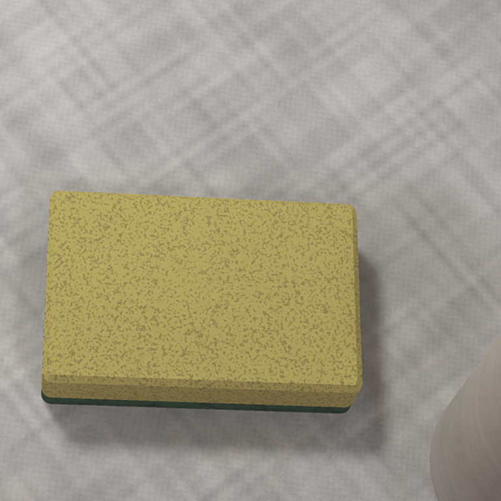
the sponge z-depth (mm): 573
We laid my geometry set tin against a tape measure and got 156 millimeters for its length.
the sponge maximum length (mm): 103
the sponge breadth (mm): 70
